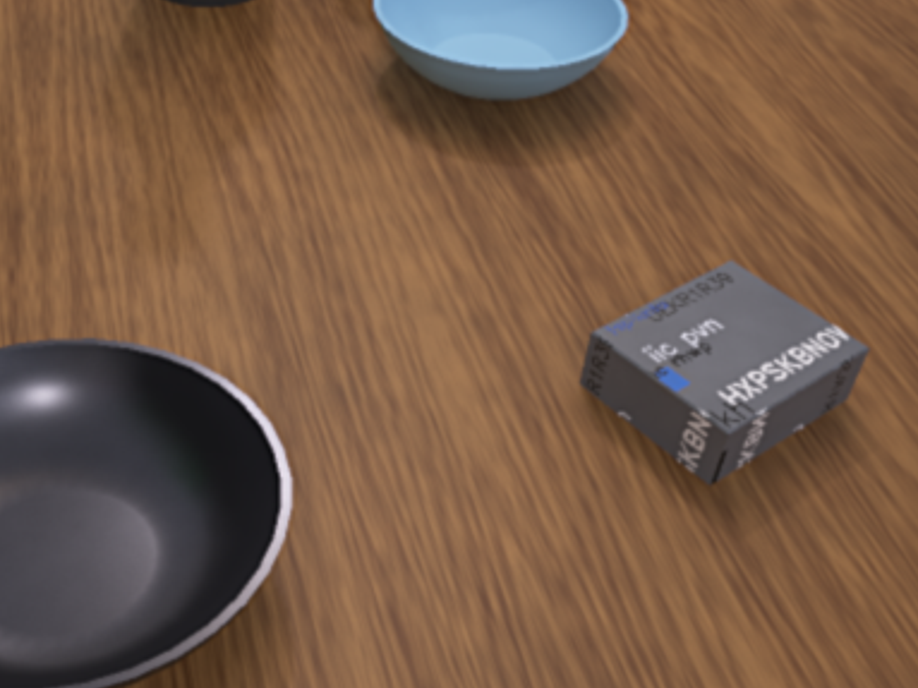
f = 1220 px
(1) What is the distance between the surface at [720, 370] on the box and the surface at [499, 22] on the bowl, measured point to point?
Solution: about 31.3 cm
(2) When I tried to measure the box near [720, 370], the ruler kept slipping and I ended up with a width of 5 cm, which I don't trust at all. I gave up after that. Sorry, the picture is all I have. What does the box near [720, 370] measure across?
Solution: about 7.2 cm
